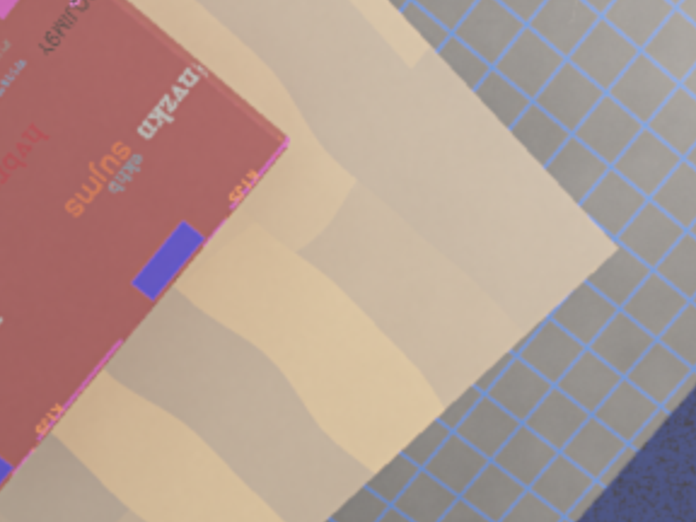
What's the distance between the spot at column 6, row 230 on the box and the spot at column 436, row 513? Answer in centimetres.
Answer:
19.9
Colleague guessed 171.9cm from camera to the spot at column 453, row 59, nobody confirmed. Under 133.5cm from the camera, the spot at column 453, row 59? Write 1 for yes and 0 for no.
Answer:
1
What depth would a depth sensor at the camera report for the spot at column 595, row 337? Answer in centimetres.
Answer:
43.6
